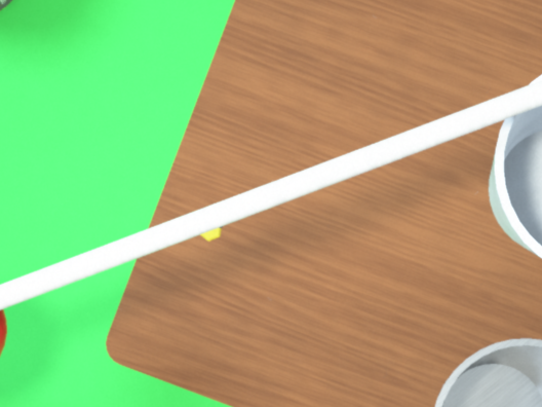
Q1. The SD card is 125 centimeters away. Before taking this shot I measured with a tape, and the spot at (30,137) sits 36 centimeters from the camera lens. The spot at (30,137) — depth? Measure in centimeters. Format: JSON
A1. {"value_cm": 36}

